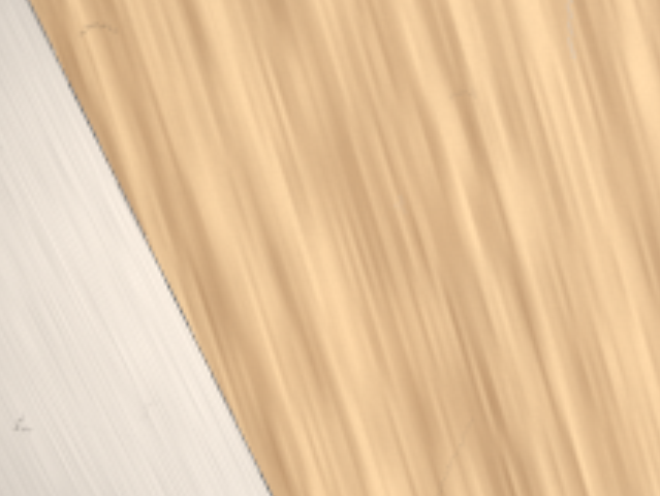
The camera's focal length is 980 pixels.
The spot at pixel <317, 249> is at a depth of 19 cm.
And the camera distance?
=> 19 cm
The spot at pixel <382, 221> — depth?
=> ~18.9 cm
